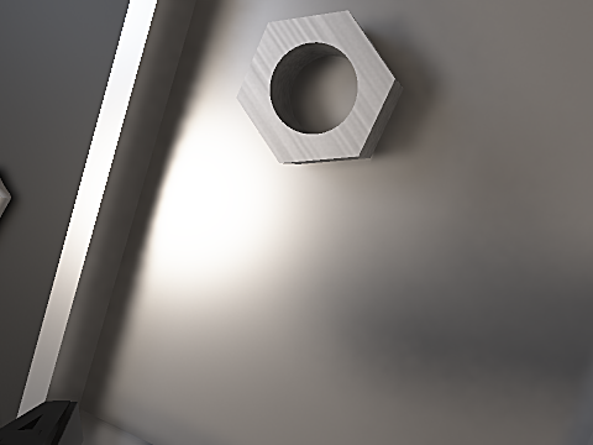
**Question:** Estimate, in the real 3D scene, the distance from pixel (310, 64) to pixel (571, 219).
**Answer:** 0.073 meters

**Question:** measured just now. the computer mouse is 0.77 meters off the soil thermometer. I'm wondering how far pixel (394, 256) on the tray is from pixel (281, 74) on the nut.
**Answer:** 0.052 meters

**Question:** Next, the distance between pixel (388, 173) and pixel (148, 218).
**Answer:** 0.067 meters

